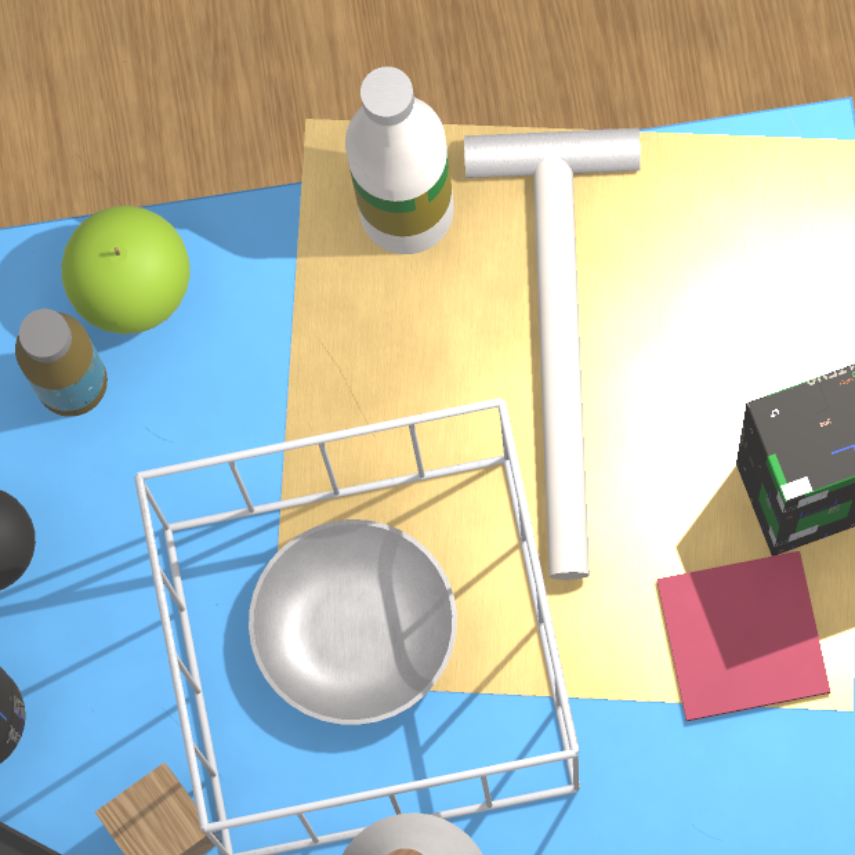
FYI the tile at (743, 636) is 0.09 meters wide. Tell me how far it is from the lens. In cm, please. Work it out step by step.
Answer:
Physical size = 9.0 cm (from the question)
Endpoints: (672, 650), (814, 621)
Size in pixels = sqrt((814 - 672)**2 + (650 - 621)**2) = 145 px
Focal length ~ 3650 px
Distance from the camera = focal length * physical size / size in pixels = 3650 * 9.0 / 145 = 226.6 cm
